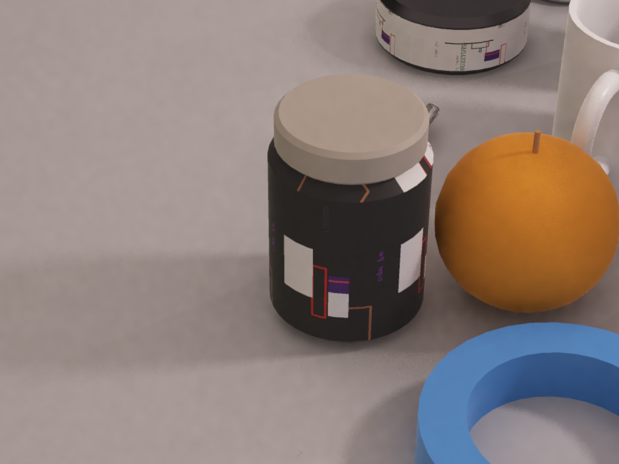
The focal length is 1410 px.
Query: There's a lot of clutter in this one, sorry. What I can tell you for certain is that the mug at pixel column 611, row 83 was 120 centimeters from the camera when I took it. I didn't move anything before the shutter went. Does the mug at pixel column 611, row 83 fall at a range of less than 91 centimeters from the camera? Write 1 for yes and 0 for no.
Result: 0
